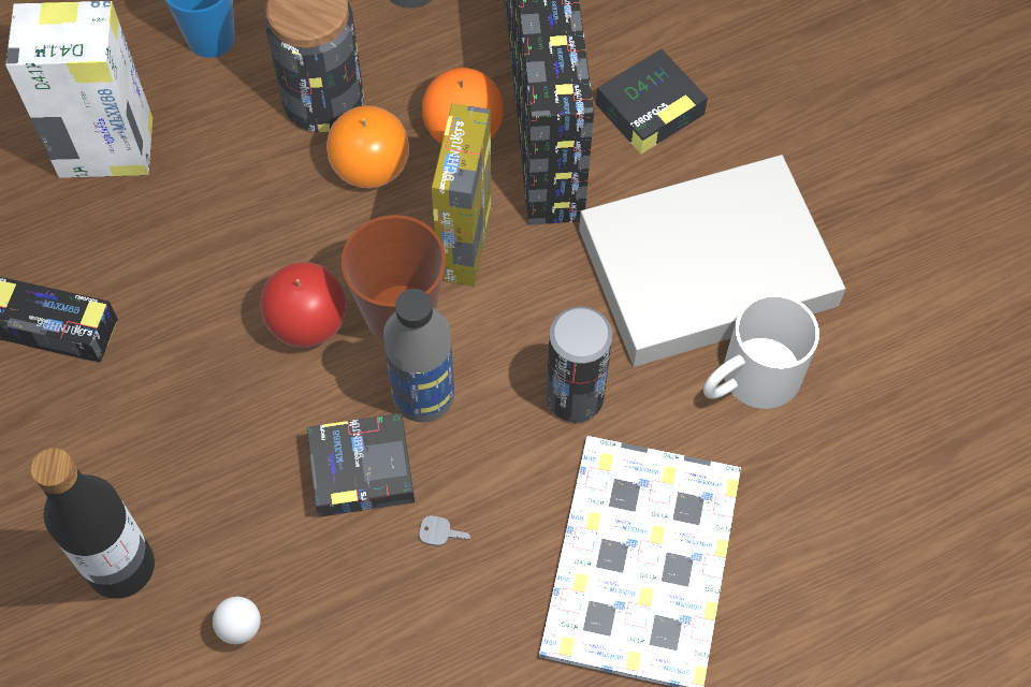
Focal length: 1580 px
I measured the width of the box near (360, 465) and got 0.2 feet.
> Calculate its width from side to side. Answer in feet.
0.2 feet
